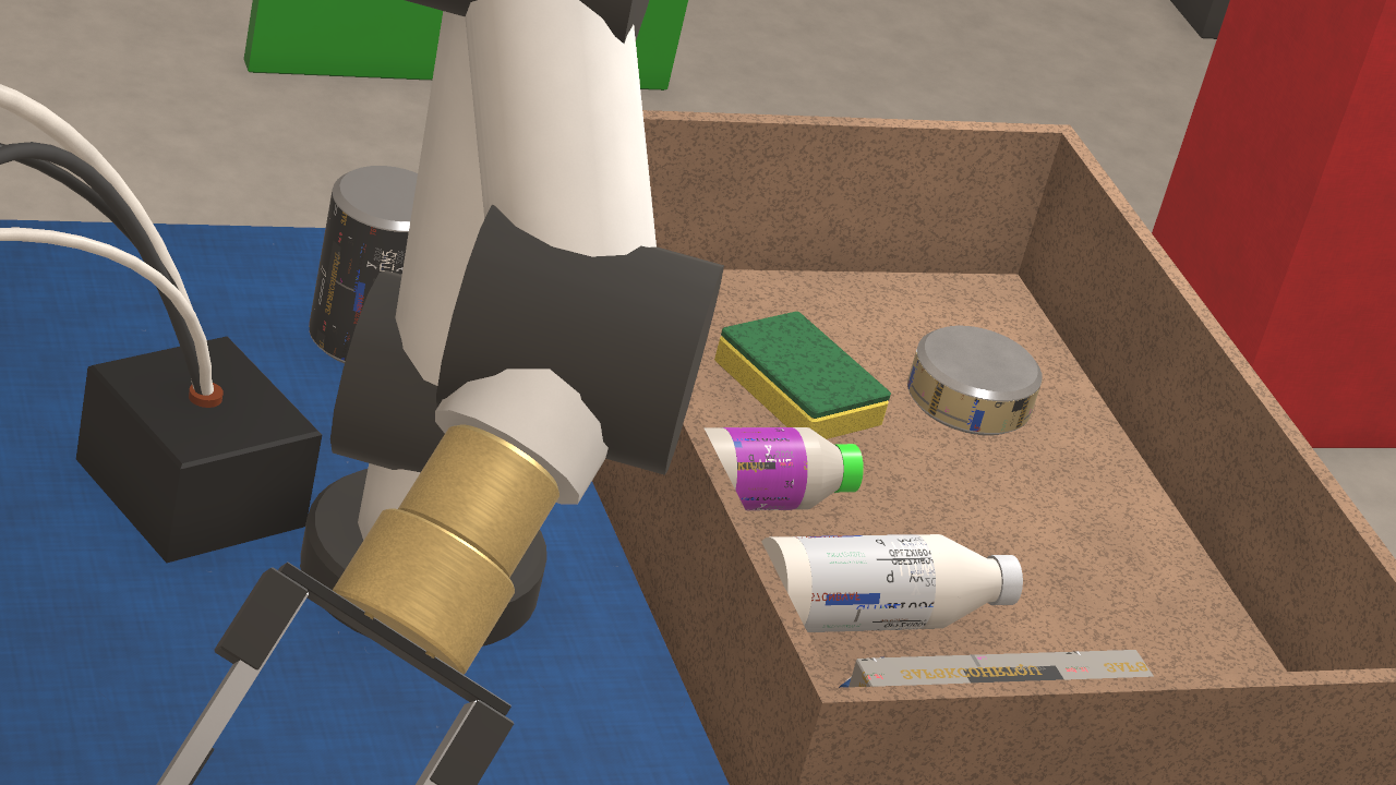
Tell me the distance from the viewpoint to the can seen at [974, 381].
The camera is 6.8 feet from the can seen at [974, 381].
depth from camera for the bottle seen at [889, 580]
6.1 feet from the camera.
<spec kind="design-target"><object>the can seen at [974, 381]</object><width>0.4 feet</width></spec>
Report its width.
The can seen at [974, 381]: about 0.3 feet.
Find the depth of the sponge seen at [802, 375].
It's about 6.8 feet away.
